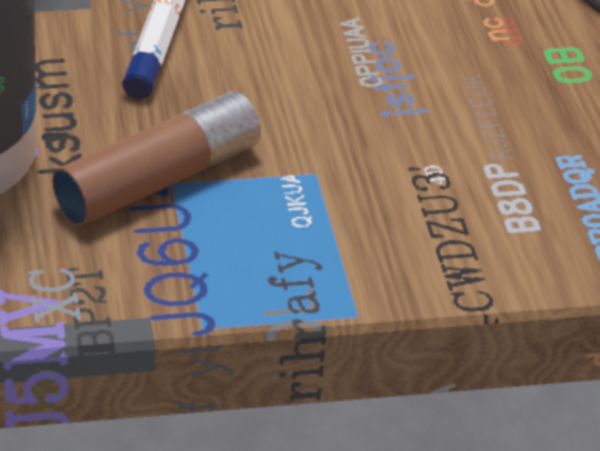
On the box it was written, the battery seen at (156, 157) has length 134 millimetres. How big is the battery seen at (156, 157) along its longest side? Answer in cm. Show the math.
Real size ≈ 13.4 cm (from the question)
Answer: 13.4 cm
